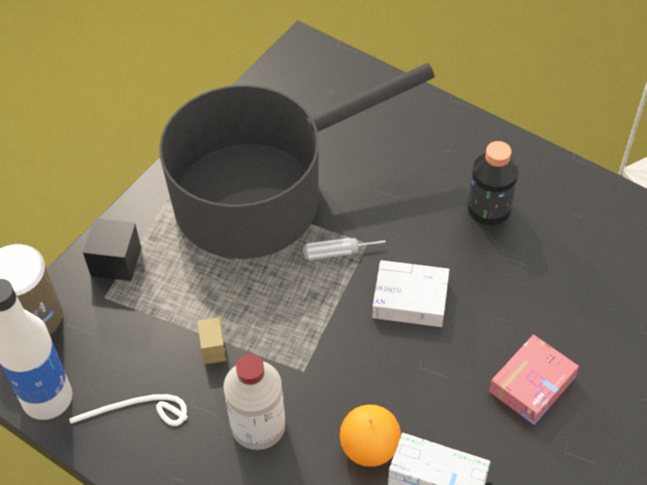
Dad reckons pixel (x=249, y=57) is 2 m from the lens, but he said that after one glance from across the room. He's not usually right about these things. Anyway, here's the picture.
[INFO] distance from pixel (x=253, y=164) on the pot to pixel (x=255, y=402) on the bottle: 0.43 m.
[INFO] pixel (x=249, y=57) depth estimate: 2.74 m.
